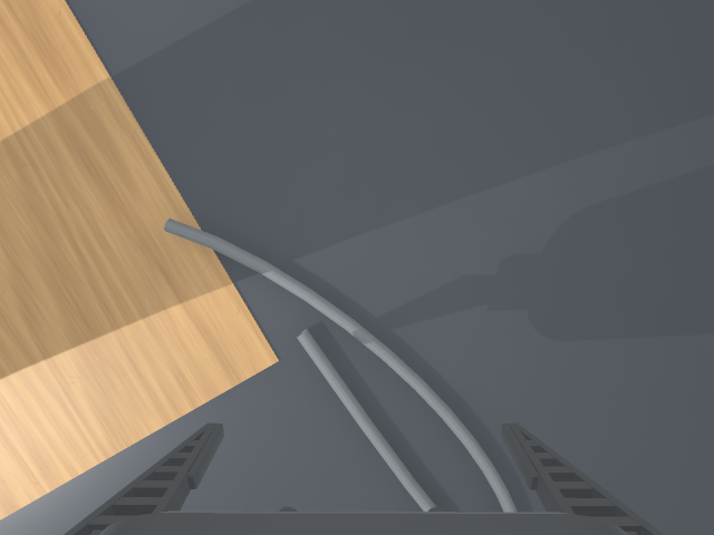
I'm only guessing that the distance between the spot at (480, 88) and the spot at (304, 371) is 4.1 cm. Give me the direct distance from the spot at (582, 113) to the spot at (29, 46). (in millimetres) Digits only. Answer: 283
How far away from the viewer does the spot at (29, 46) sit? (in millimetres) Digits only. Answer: 179
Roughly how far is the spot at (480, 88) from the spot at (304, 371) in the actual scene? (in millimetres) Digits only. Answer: 176
